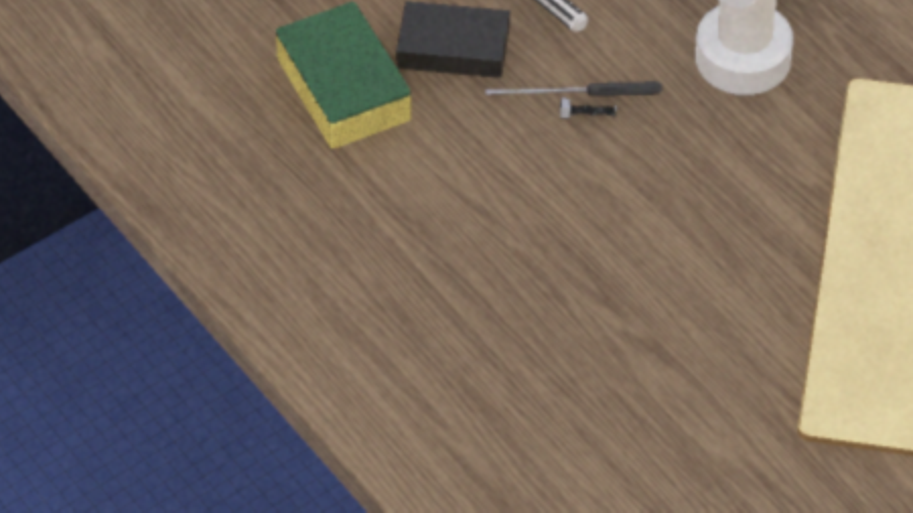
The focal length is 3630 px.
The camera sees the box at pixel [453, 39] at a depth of 2.94m.
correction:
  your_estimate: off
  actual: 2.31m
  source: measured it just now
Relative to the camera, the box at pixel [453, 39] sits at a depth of 2.31m.
